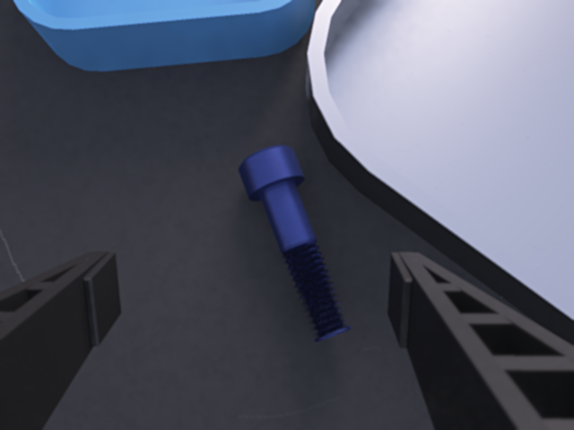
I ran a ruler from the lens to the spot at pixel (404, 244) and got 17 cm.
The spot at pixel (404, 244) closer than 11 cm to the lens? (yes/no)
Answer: No.
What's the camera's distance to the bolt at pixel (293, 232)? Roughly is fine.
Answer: That's 16 cm.
